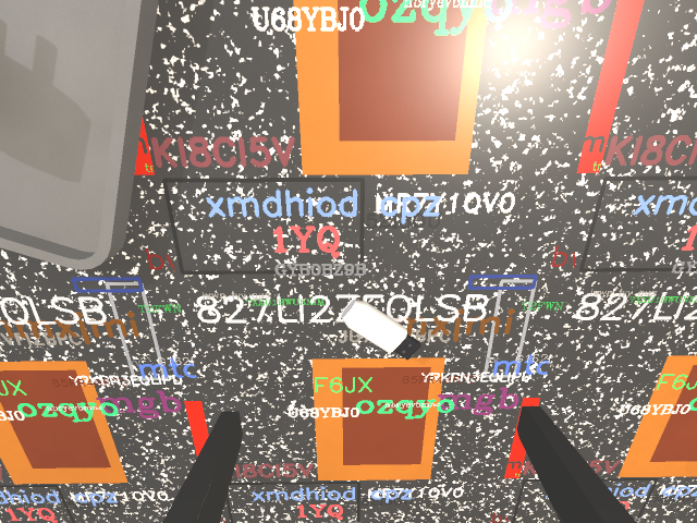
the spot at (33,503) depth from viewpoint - 0.262 meters
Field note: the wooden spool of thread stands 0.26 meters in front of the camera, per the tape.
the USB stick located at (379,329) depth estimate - 0.196 meters
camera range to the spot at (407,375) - 0.22 meters
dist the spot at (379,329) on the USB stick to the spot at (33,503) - 0.288 meters
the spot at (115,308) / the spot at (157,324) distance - 0.023 meters
